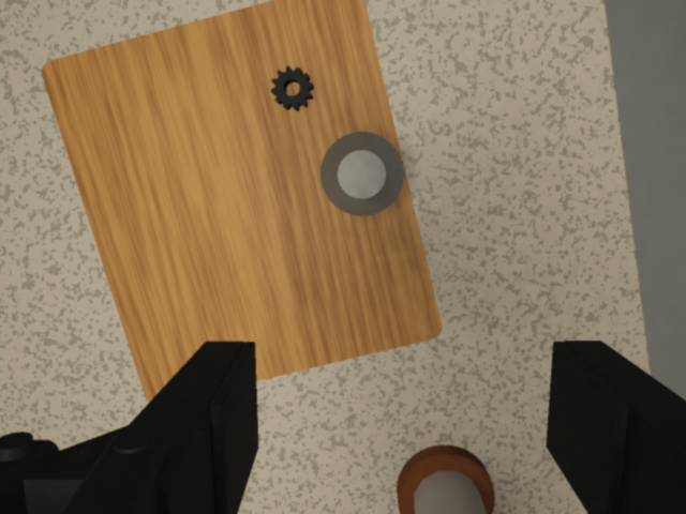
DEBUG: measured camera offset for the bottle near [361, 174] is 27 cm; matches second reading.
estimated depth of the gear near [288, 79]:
36 cm
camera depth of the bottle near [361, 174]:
27 cm
